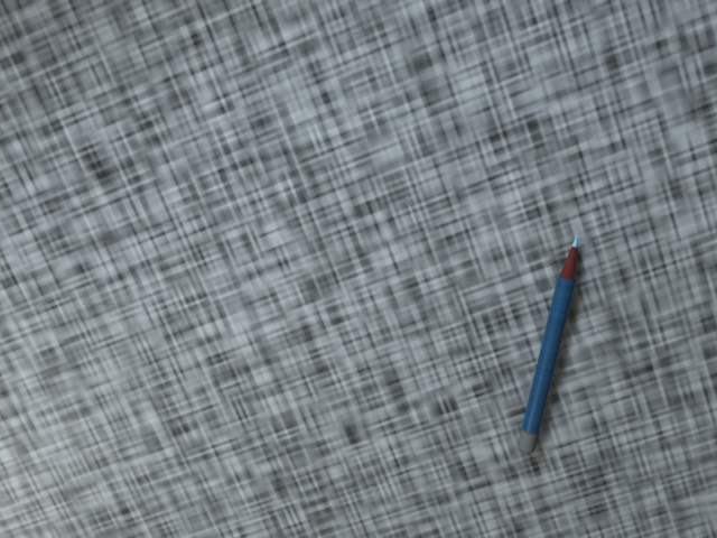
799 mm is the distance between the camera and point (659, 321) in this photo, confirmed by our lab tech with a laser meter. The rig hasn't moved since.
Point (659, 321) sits 799 mm from the camera.
